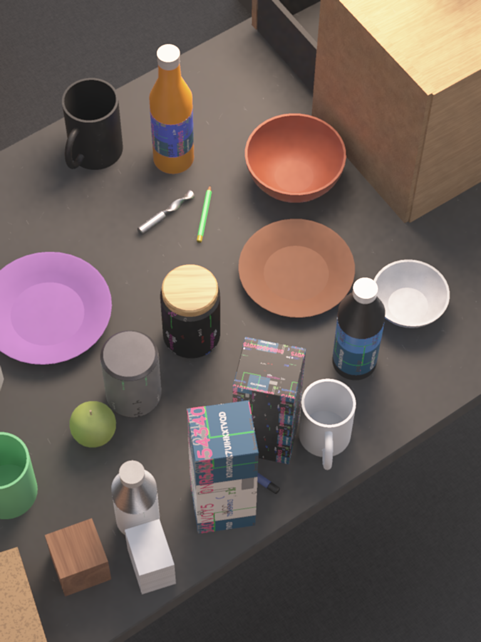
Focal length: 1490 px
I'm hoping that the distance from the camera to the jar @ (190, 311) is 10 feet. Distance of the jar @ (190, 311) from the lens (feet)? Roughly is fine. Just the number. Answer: 6
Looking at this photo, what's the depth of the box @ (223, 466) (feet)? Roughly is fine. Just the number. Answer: 6
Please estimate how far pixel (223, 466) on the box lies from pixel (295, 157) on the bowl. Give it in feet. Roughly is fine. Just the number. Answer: 2
